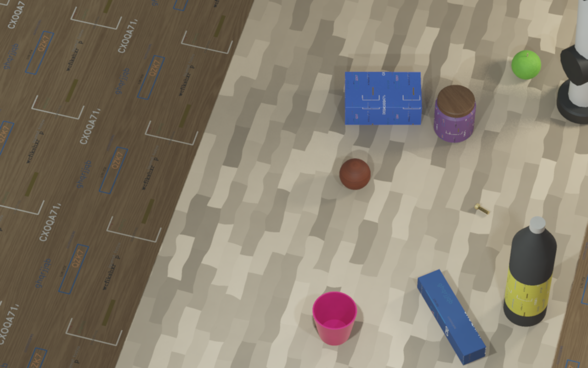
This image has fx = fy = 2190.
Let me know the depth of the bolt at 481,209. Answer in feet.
15 ft
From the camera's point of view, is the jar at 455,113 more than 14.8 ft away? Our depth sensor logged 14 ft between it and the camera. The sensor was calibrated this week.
nope
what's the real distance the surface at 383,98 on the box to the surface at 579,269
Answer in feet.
2.7 ft
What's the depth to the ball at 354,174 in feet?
13.9 ft
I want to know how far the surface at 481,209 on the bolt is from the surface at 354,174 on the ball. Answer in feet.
0.8 ft
